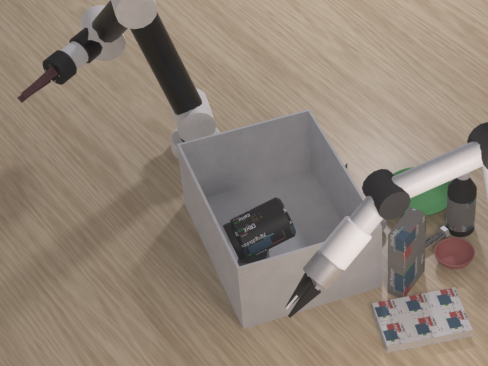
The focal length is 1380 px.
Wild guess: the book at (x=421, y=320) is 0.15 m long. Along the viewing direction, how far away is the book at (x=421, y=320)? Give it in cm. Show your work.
Physical span: about 17.7 cm
Opposite edges: (378, 328), (464, 311)
Span in pixels = sqrt((464 - 378)^2 + (328 - 311)^2) = 88 px
Distance from the camera = focal length * physical span / span in pixels = 1380 * 17.7 / 88 = 277.6 cm
